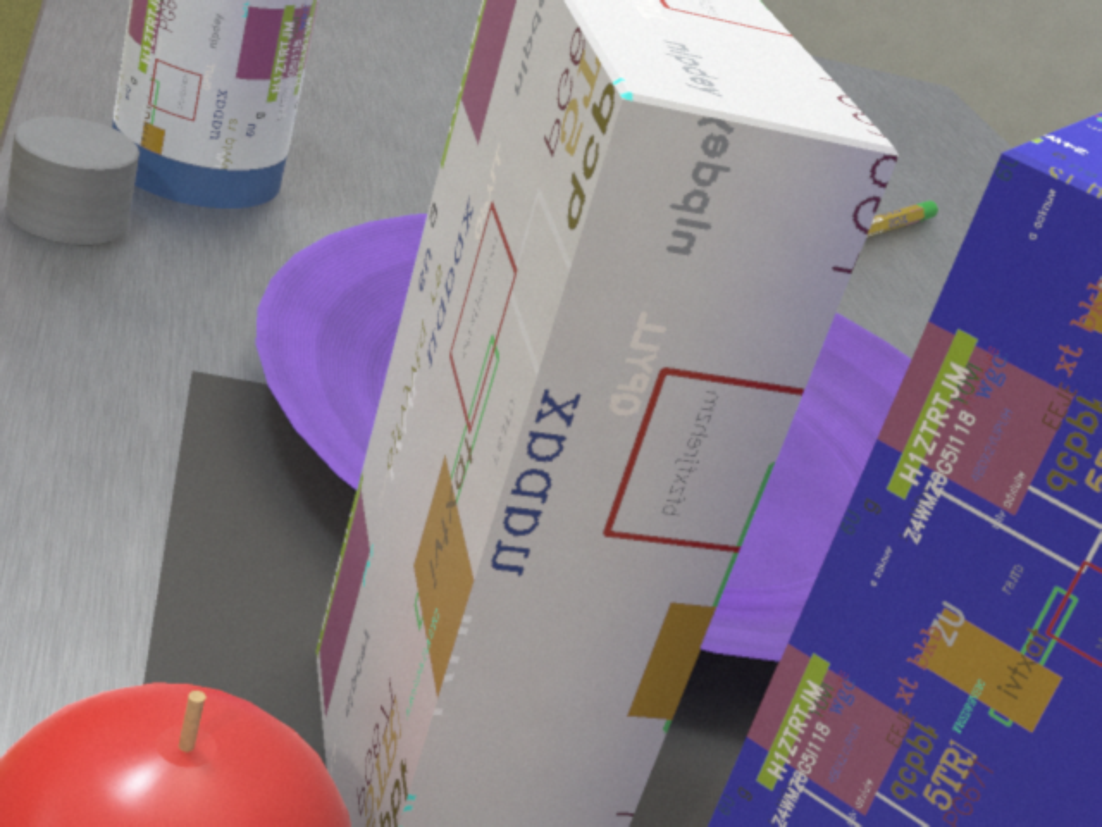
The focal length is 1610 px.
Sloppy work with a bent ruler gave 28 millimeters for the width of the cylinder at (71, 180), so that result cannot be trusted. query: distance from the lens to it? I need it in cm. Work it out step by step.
Actual span: about 3.7 cm
Edges: (11, 171), (134, 191)
Span in pixels = sqrt((134 - 11)^2 + (191 - 171)^2) = 125 px
Depth = focal length * actual span / span in pixels = 1610 * 3.7 / 125 = 47.7 cm
